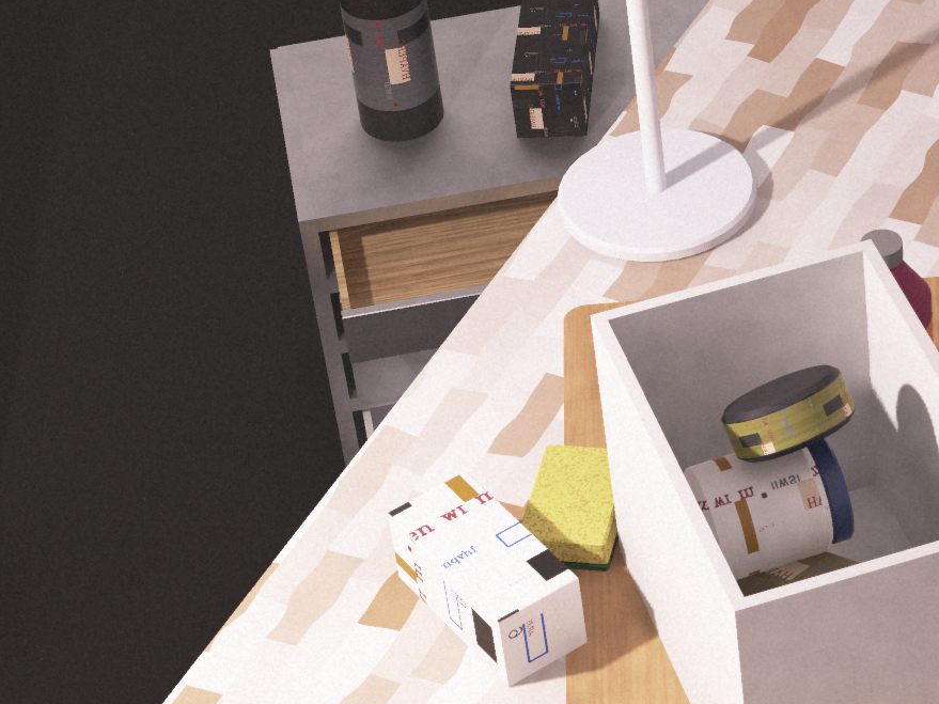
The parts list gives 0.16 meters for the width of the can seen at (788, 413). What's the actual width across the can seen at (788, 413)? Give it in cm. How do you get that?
Real size = 16.0 cm, as given
No estimate is needed, so the answer is 16.0 cm.
